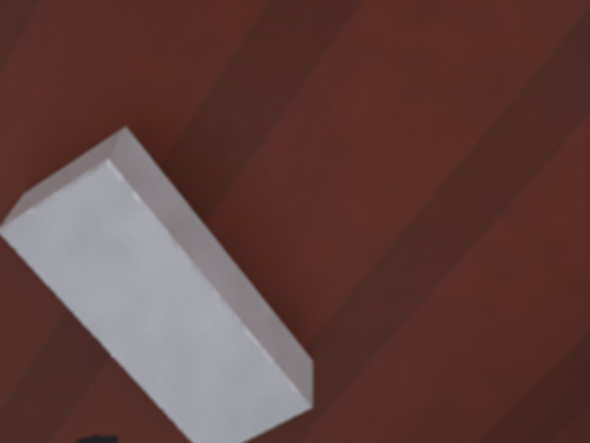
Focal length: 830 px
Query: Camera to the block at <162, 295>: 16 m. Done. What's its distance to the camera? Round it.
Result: It looks closer to 16 cm, so I'd double-check that 16 m.
